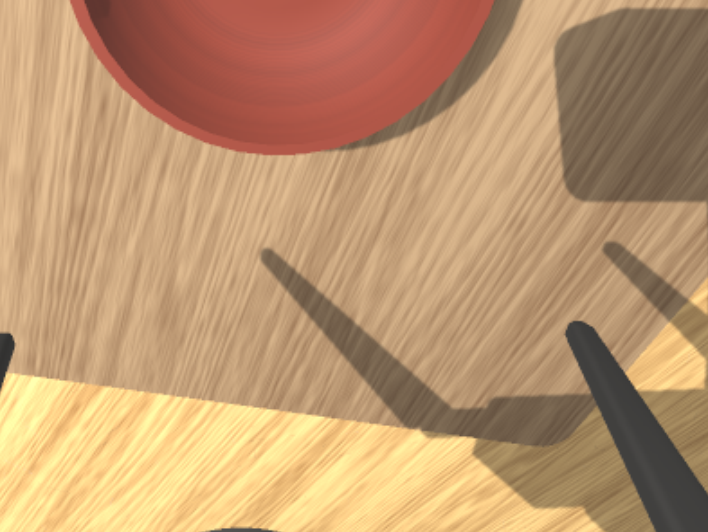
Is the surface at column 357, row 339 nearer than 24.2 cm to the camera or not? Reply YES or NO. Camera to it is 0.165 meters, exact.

YES

